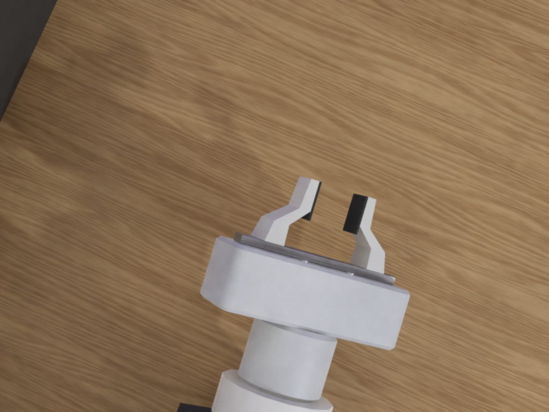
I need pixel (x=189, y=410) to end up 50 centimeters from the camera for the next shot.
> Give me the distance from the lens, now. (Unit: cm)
About 58.8 centimeters.
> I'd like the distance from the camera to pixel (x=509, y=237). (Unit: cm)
Pixel (x=509, y=237) sits about 68.6 centimeters away.
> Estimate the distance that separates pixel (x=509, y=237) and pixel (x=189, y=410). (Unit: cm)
Around 27.5 centimeters, point to point.
